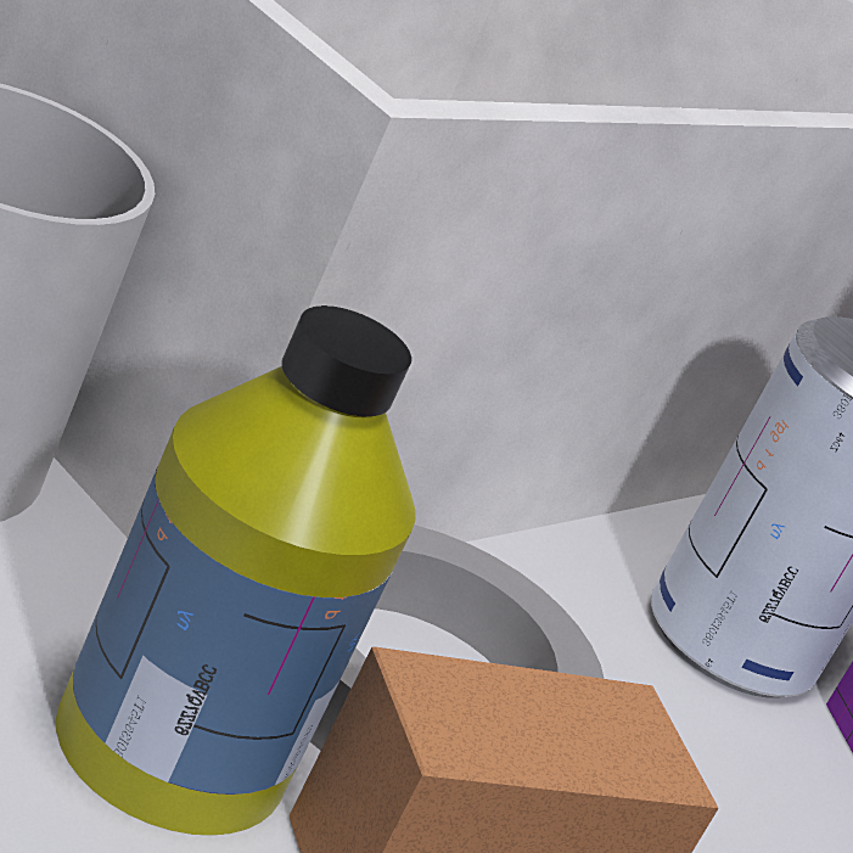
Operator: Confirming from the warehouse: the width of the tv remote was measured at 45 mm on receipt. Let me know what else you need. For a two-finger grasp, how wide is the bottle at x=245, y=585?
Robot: ~64 mm.
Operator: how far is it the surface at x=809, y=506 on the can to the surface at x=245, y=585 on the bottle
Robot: ~244 mm.
